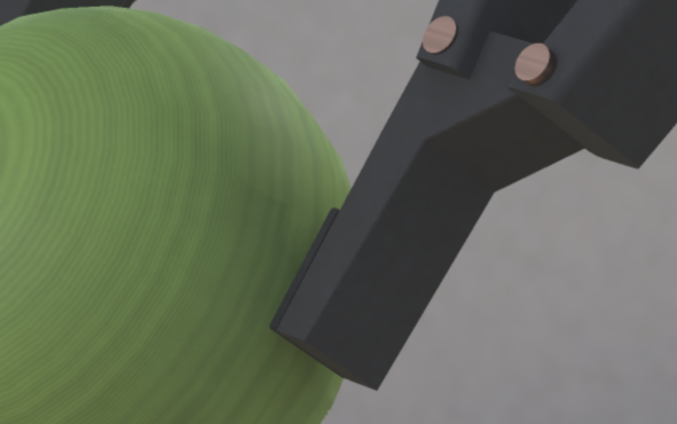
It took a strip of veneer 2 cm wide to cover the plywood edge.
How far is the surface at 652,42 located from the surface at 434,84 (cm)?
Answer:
2.7 cm
